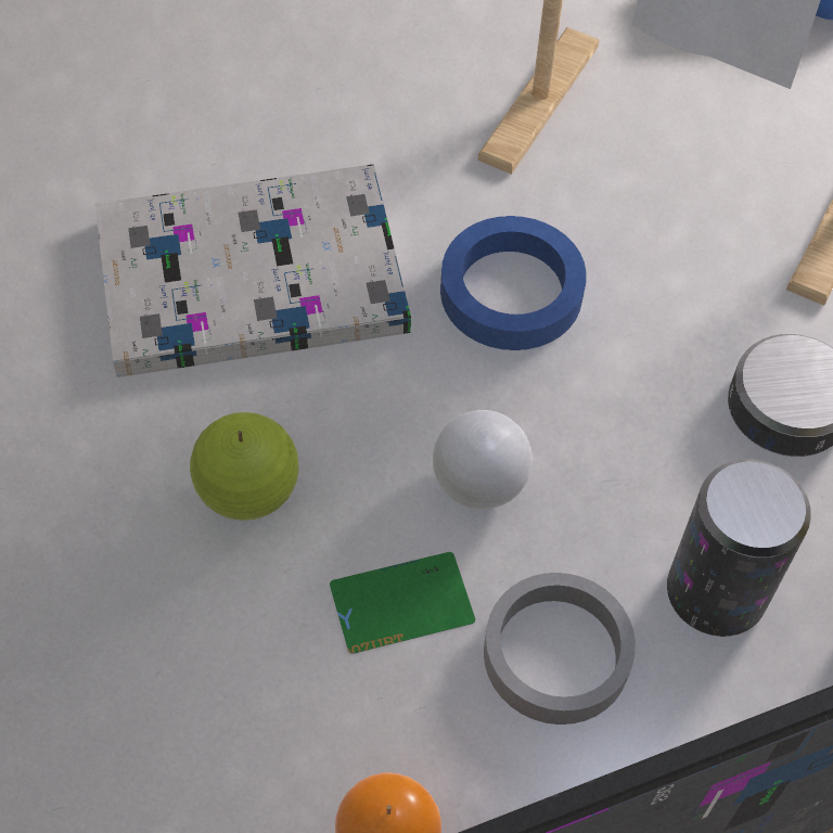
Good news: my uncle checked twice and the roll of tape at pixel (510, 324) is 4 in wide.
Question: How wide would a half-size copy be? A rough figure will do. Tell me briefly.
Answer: It works out to 2 in.

